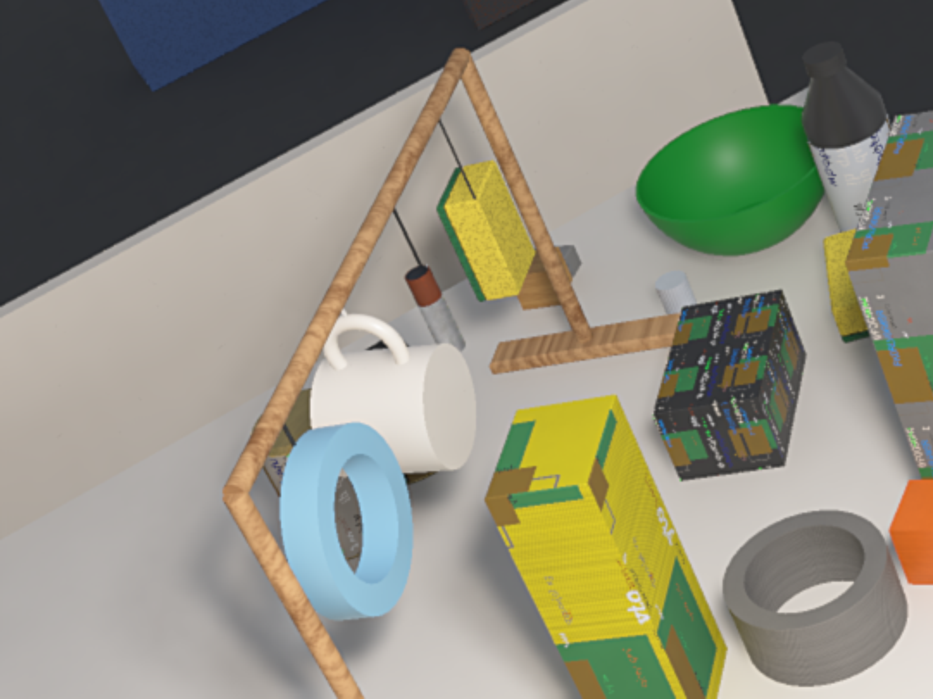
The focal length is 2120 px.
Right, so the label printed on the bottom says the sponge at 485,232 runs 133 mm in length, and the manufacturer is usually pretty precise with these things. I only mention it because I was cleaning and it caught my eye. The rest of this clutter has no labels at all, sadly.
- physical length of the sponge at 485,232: 133 mm
